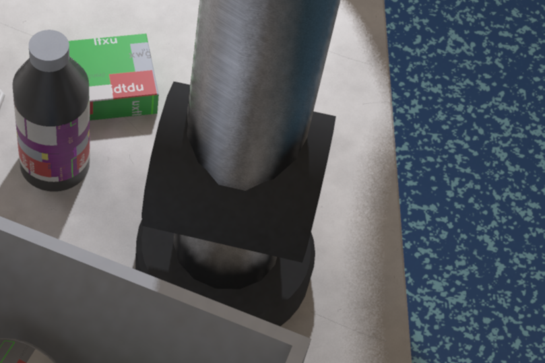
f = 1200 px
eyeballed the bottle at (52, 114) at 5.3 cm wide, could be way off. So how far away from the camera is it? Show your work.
True span ≈ 5.7 cm
Edges: (15, 112), (89, 108)
Apparent span = √((89 − 15)² + (112 − 108)²) = 74 px
Depth = focal length × true span / apparent span = 1200 × 5.7 / 74 = 92.4 cm
